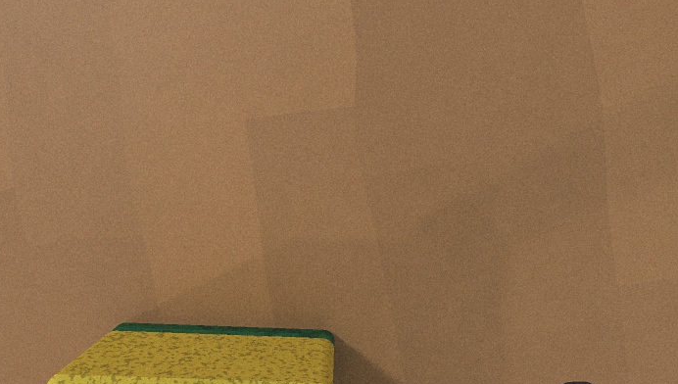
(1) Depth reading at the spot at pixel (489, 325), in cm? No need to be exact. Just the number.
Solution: 16
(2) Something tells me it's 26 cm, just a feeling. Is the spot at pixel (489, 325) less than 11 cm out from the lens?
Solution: nope
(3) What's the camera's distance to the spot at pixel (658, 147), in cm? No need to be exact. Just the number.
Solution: 15
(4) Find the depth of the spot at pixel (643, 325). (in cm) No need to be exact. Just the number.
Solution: 16
